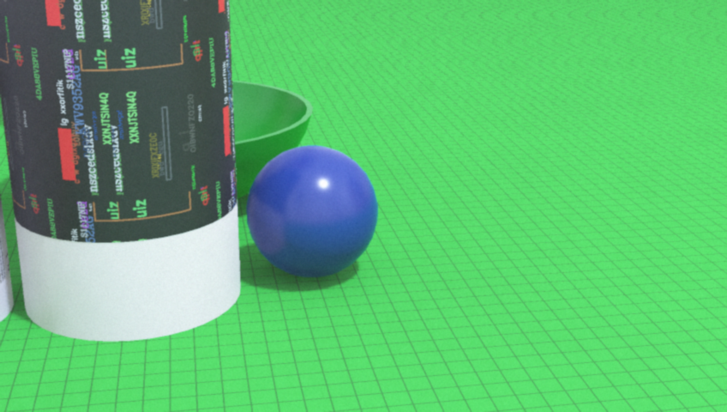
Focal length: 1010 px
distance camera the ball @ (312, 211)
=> Roughly 0.409m from the viewpoint.
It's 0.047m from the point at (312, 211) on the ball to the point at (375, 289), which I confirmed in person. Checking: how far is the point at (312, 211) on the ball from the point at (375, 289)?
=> The answer is 0.047m.
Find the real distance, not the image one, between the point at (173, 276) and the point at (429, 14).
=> I get 0.815m.
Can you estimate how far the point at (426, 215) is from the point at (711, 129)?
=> I get 0.265m.
